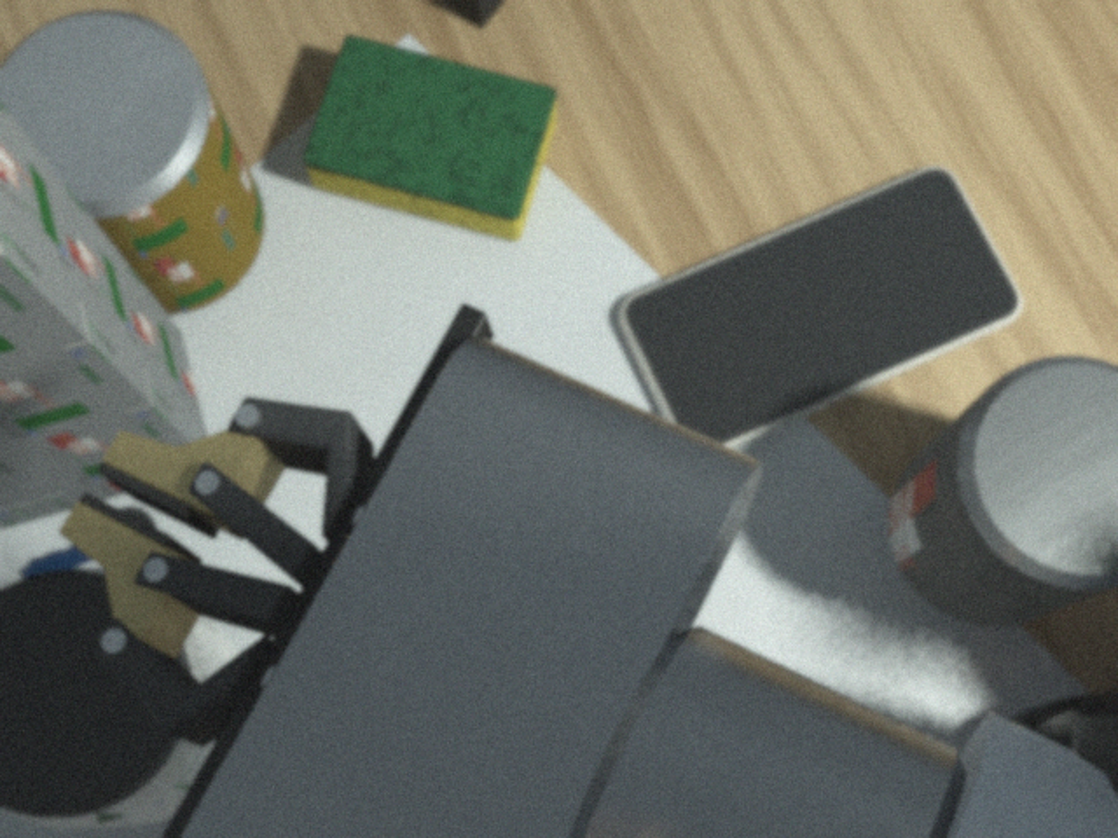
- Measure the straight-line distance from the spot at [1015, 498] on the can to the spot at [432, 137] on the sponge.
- I get 25.6 cm.
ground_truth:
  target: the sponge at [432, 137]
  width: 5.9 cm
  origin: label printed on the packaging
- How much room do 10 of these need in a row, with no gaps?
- Going by the figure you gave, it's 59 cm.
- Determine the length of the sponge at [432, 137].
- It's 8.7 cm long.
